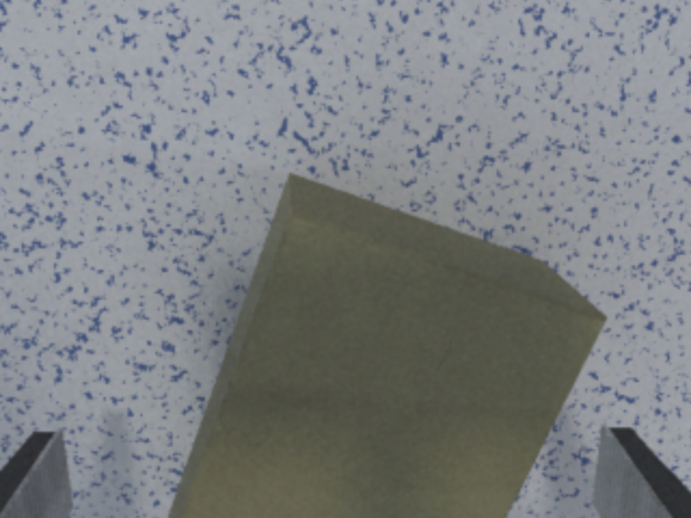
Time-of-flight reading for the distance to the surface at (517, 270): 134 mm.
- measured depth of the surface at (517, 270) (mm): 134
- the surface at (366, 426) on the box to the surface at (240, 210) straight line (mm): 51
